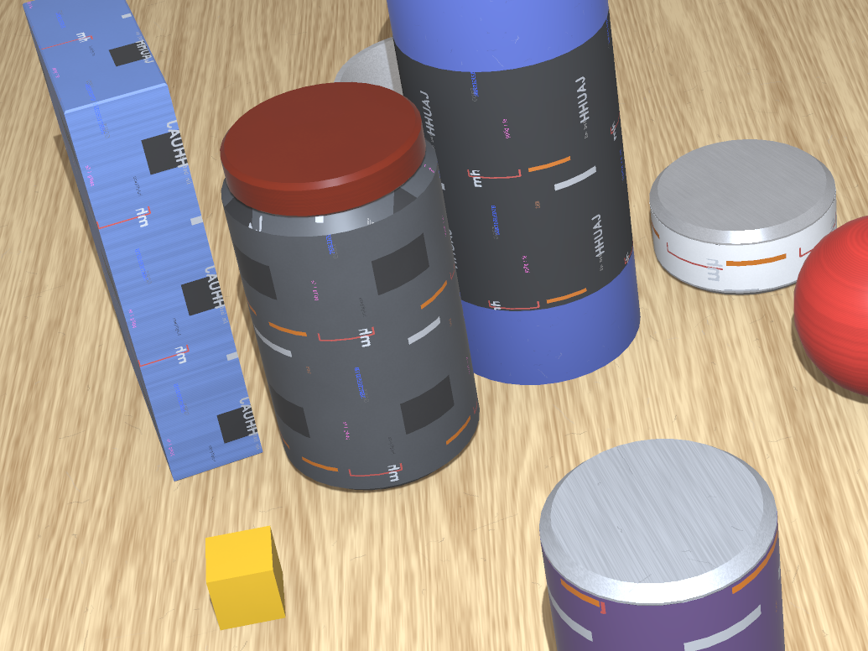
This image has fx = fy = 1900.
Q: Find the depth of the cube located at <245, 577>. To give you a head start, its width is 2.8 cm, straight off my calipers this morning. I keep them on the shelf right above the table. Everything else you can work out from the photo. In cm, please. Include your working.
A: True size ≈ 2.8 cm (from the question)
Edge pixels: (207, 585), (281, 570)
Apparent size = √((281 − 207)² + (585 − 570)²) = 76 px
Distance from the camera = focal length × true size / apparent size = 1900 × 2.8 / 76 = 70.0 cm
